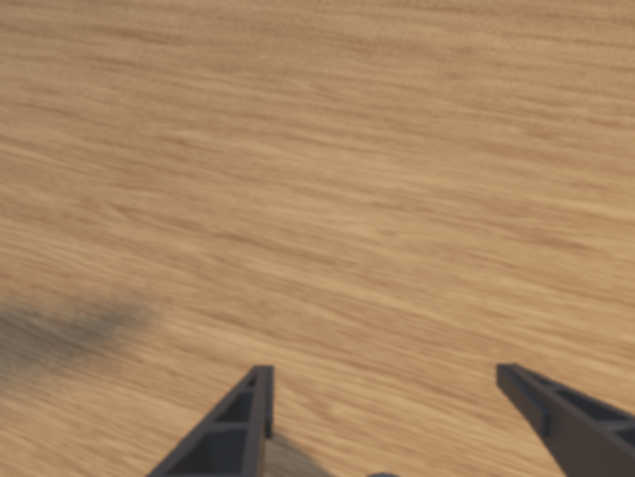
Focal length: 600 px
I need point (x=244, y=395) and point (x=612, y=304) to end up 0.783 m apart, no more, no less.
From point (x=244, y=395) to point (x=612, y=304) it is 0.305 m.
